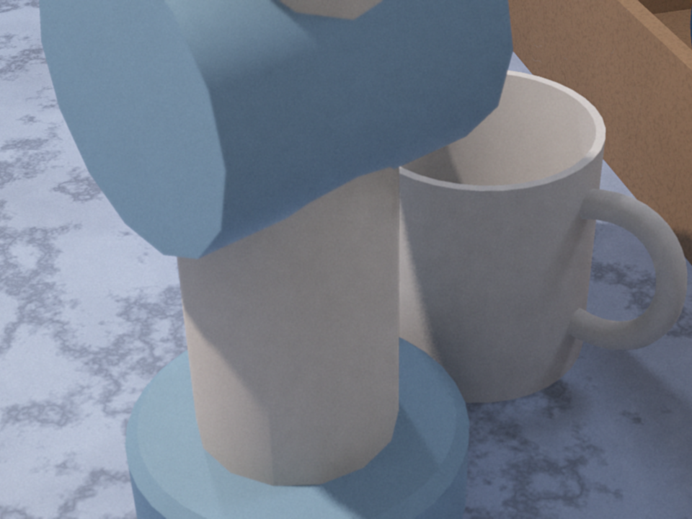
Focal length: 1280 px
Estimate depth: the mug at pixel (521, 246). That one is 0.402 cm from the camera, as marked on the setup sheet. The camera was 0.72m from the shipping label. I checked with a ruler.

Roughly 0.402m. The 0.402 cm figure must have the wrong number or unit.

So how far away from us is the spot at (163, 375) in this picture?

Roughly 0.401m

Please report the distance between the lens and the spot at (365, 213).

Roughly 0.318m

